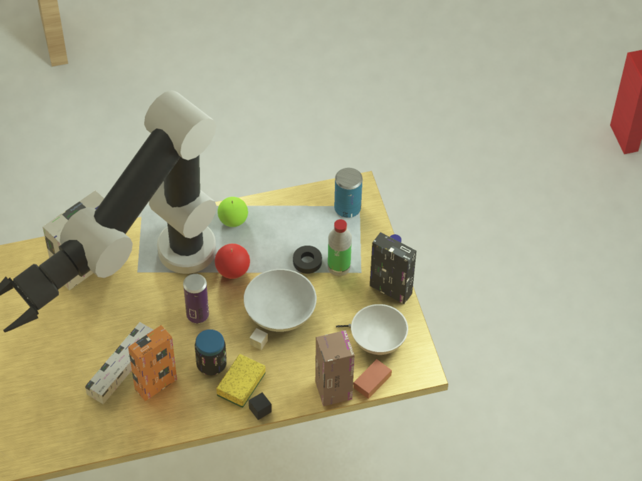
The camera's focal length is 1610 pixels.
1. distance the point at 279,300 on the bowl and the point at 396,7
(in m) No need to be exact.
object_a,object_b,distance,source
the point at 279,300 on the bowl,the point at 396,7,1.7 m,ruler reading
1.7 m
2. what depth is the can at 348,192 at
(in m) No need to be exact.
3.8 m
